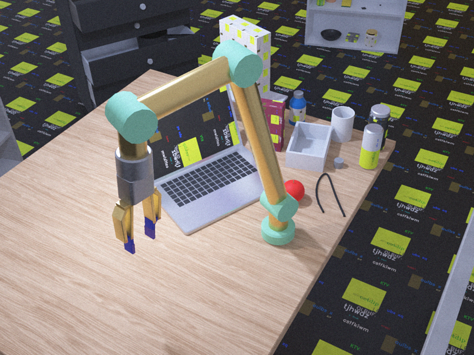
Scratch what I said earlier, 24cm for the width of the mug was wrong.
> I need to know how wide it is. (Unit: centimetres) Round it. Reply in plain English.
Approximately 7cm.
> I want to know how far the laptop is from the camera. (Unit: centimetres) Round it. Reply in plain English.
Looks like 159cm.
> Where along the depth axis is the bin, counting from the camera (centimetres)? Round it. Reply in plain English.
It's roughly 167cm from the lens.
